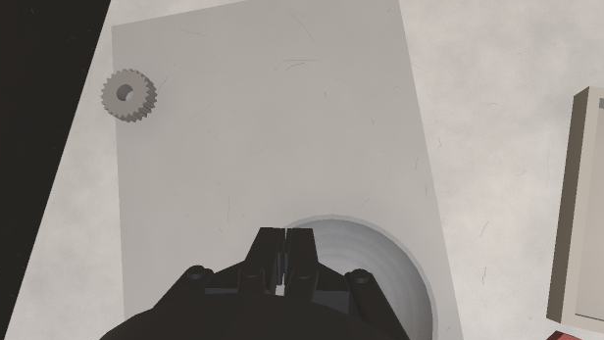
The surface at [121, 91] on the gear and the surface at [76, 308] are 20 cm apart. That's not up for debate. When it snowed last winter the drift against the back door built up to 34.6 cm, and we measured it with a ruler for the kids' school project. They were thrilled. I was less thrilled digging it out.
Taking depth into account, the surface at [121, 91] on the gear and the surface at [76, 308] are 20 cm apart.
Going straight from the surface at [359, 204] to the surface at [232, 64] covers 17.6 cm.
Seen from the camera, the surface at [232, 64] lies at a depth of 38.9 cm.
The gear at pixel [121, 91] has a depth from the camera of 38.6 cm.
